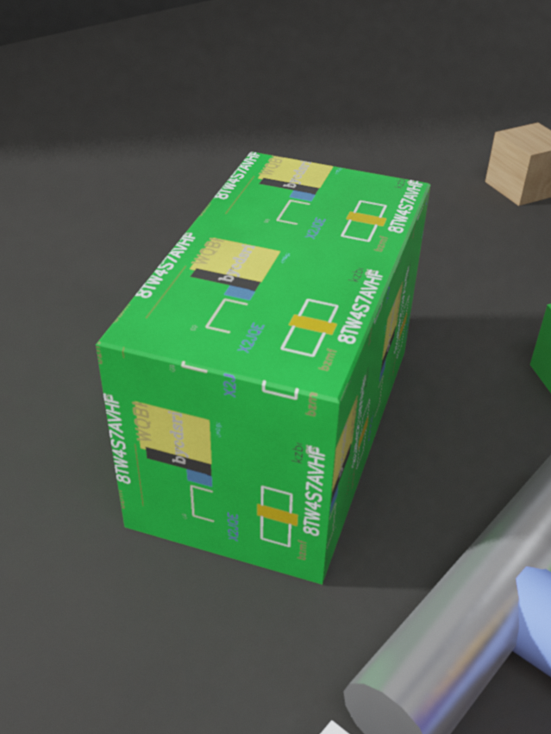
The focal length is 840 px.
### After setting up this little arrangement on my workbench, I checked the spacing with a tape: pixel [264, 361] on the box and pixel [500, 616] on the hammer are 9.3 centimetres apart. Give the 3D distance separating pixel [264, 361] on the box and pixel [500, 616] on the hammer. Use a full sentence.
The Euclidean distance from pixel [264, 361] on the box to pixel [500, 616] on the hammer measures 9.3 centimetres.

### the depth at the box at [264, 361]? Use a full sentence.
The z-distance from the camera to the box at [264, 361] is 21.9 centimetres.

